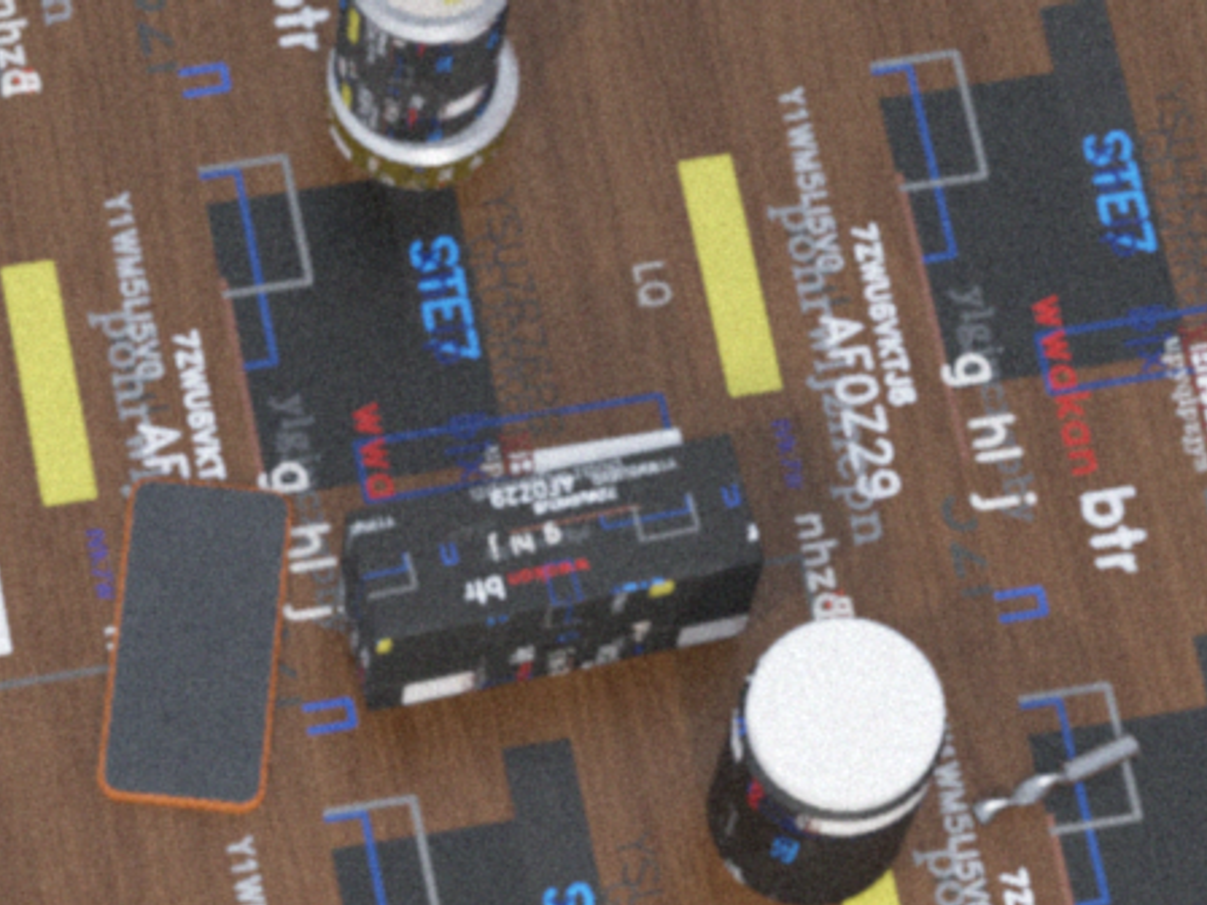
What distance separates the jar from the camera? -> 2.36 meters
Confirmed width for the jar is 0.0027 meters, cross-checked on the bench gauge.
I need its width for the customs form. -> Roughly 0.08 meters. The 0.0027 meters figure must have the wrong number or unit.
